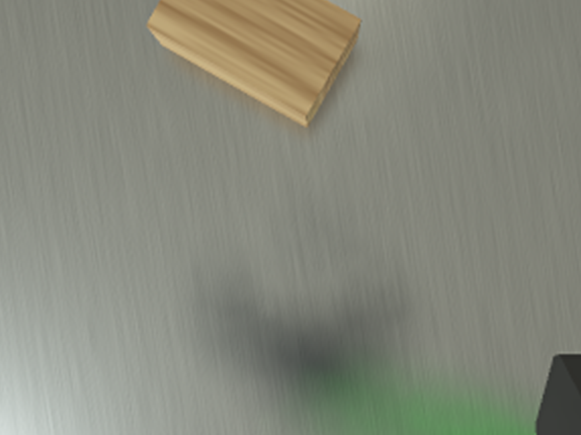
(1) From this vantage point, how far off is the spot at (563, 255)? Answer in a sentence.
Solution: Measured from the camera, the spot at (563, 255) is 13.4 inches away.
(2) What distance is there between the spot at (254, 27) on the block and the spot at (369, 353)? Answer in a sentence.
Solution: Taking depth into account, the spot at (254, 27) on the block and the spot at (369, 353) are 5.7 inches apart.
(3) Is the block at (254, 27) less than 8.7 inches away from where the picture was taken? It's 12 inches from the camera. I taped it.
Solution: no
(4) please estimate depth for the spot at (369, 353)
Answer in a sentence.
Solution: The spot at (369, 353) has a depth from the camera of 13.1 inches.
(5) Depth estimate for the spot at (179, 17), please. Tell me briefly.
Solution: The spot at (179, 17) sits 12 inches from the camera.
